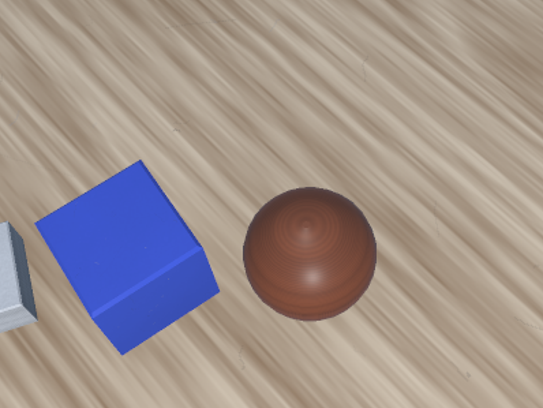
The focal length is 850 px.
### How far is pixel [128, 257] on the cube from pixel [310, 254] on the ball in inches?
2

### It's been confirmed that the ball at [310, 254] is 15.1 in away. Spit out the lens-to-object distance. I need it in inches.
15.1

